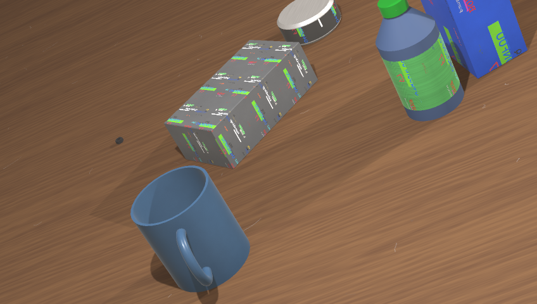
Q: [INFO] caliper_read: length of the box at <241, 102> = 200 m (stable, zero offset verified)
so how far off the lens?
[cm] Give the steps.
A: 200 m can't be right, so I'll go by the picture.
Actual size ≈ 20.0 cm
Endpoints: (185, 158), (301, 46)
Size in the image = sqrt((301 - 185)^2 + (158 - 46)^2) = 161 px
Focal length ≈ 970 px
Distance from the camera = focal length * actual size / size in the image = 970 * 20.0 / 161 = 120.5 cm
